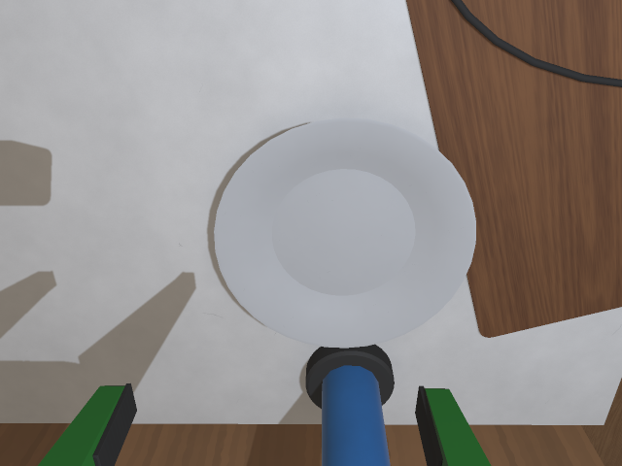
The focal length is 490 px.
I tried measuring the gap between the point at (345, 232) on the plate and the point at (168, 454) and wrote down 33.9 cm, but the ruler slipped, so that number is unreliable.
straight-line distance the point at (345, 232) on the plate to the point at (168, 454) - 36.7 cm
